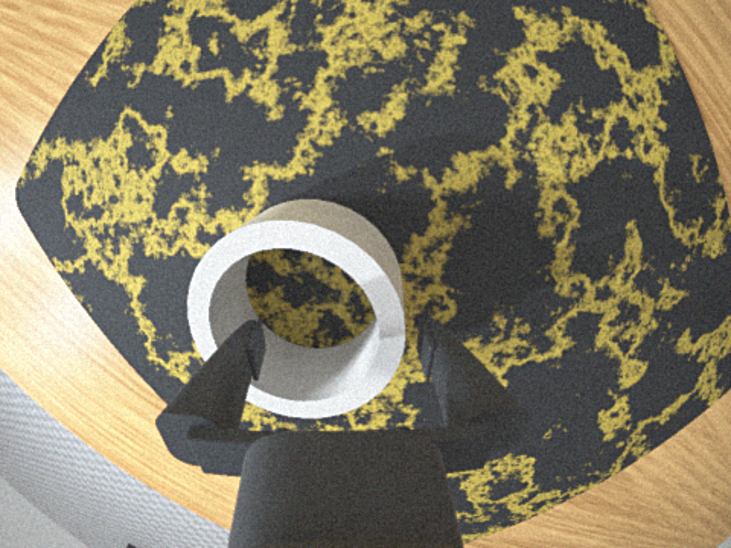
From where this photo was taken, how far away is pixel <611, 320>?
approximately 19.4 centimetres
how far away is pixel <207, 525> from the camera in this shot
approximately 164.7 centimetres
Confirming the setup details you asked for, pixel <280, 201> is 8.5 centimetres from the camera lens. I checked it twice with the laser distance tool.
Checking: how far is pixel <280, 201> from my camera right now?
8.5 centimetres
